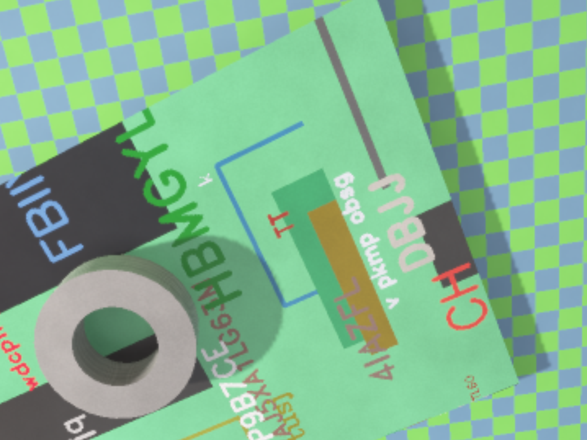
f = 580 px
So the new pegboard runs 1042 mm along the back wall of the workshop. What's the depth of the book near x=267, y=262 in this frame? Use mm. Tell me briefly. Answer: Roughly 222 mm.
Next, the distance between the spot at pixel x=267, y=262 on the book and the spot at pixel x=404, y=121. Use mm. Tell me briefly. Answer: ~70 mm
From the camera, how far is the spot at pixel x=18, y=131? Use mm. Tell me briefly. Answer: About 209 mm.
